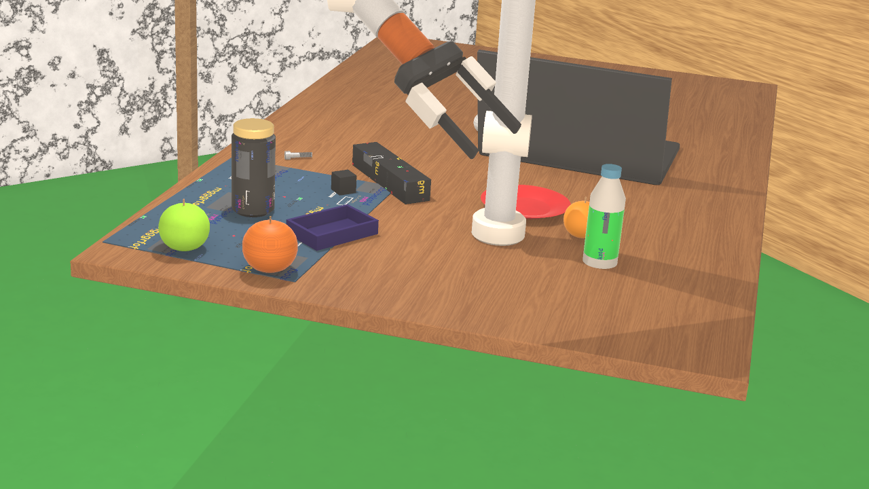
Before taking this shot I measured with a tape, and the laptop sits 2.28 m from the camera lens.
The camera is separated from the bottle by 1.93 m.
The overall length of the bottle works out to 0.16 m.
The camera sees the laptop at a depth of 2.28 m.
